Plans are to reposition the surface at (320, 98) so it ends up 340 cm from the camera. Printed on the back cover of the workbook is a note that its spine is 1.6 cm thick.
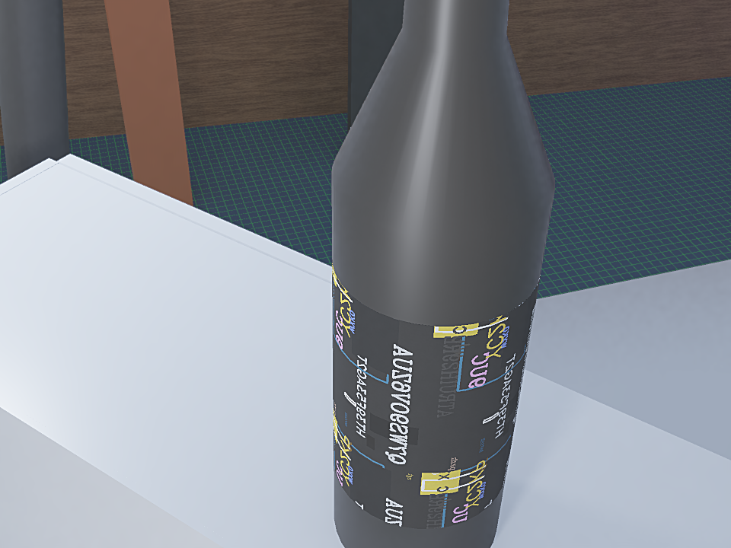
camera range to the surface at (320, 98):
356.9 cm
